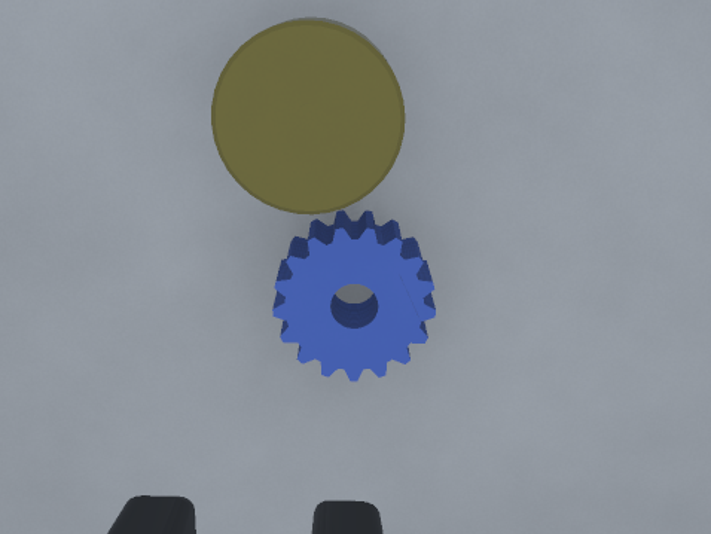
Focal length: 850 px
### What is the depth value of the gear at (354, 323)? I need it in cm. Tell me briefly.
Relative to the camera, the gear at (354, 323) sits at a depth of 23.5 centimeters.

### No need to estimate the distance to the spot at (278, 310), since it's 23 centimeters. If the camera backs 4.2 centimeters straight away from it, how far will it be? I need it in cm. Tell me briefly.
It works out to 27.2 centimeters.

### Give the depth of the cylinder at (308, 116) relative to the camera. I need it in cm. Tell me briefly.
The camera sees the cylinder at (308, 116) at a depth of 20.6 centimeters.

